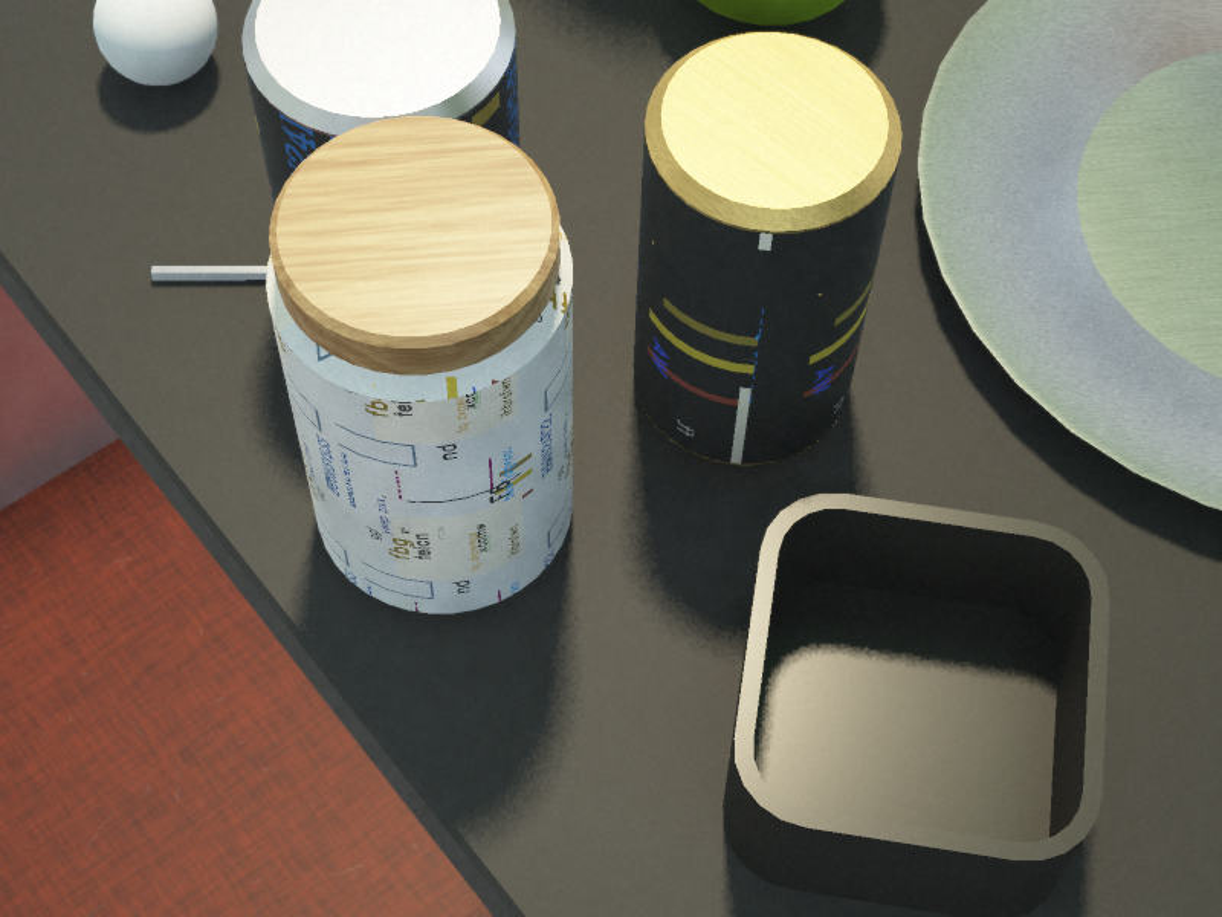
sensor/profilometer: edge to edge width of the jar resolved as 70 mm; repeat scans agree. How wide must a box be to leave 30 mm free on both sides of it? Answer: 130 mm.
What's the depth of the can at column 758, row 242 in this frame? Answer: 497 mm.
